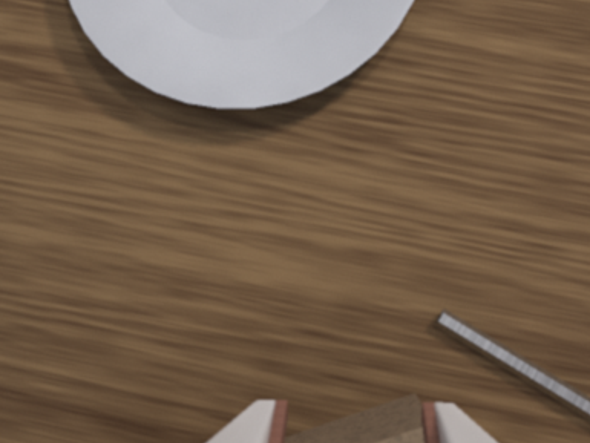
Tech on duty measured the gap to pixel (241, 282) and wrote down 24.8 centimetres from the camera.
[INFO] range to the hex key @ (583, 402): 22.4 centimetres
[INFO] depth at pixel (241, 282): 24.8 centimetres
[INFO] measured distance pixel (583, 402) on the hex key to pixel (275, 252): 11.8 centimetres
